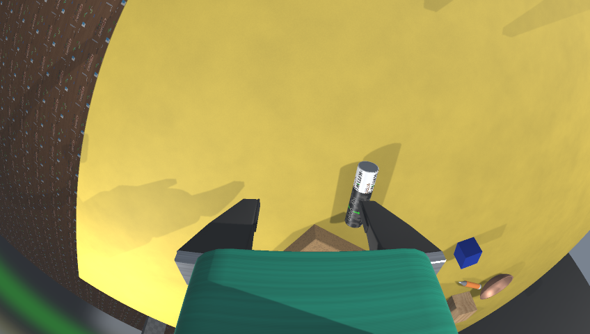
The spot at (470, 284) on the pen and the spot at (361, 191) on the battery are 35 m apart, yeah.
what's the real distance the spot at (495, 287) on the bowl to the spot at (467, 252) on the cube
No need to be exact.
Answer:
around 27 cm
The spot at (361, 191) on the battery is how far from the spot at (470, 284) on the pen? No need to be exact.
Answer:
About 35 cm, going by the photo. Is 35 m a typo?
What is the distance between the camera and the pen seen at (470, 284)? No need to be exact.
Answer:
around 35 cm
